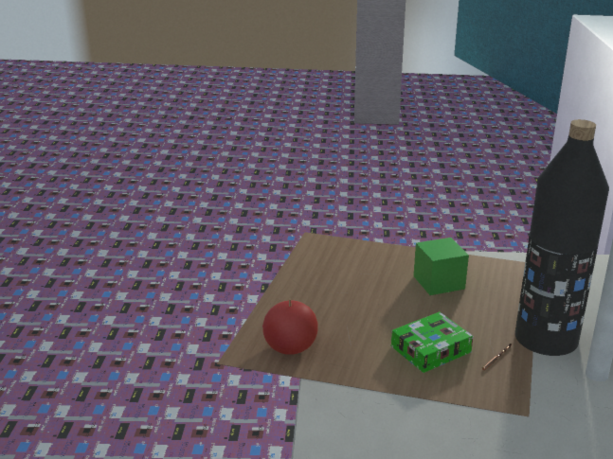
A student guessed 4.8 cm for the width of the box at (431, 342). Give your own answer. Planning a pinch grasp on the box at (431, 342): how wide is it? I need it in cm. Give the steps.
Depth ~ 101.8 cm
Endpoints: (401, 354), (462, 328)
Size in pixels = sqrt((462 - 401)**2 + (354 - 328)**2) = 66 px
Focal length ~ 770 px
True size = depth * size in pixels / focal length = 101.8 * 66 / 770 = 8.7 cm
